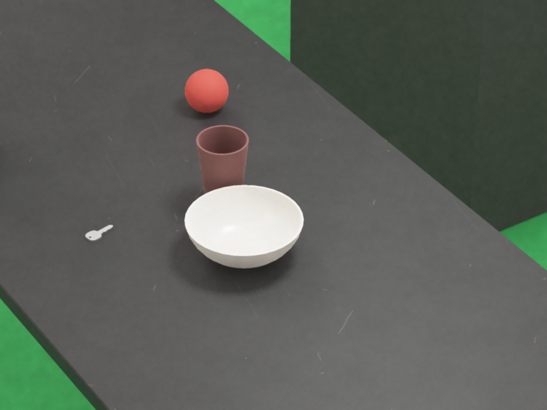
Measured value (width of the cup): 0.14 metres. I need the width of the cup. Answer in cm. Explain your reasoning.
True span = 14.0 cm (from the question)
Answer: 14.0 cm
